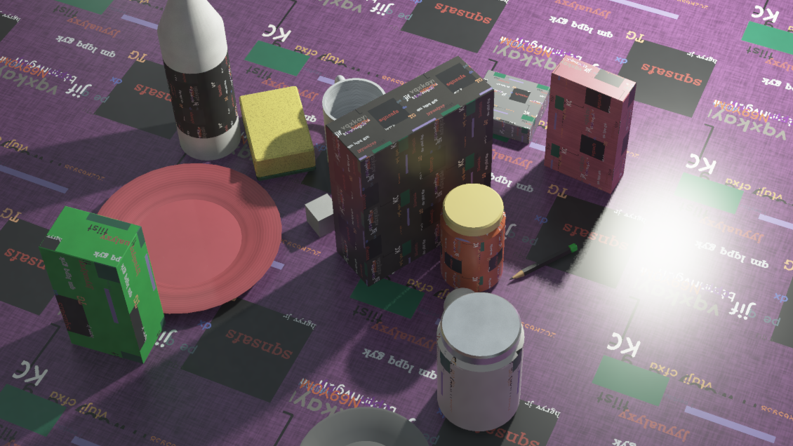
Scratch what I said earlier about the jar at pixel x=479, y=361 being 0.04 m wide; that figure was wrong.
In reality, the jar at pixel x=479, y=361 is 0.09 m wide.
